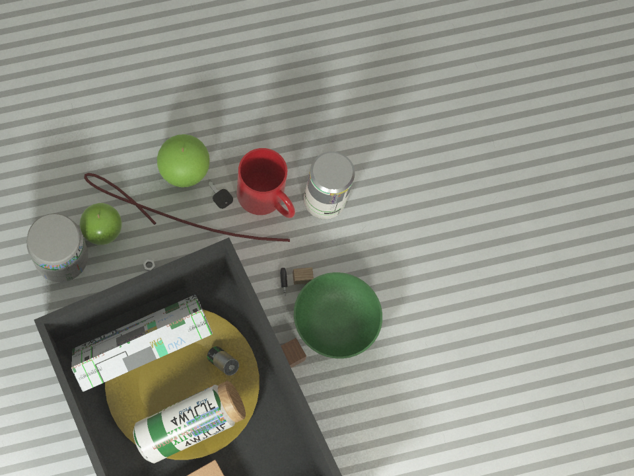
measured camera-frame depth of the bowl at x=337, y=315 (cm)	163
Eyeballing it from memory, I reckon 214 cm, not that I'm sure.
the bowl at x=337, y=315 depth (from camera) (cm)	163
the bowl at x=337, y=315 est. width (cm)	13
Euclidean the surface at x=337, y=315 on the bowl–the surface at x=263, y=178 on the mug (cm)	25
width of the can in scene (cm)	6
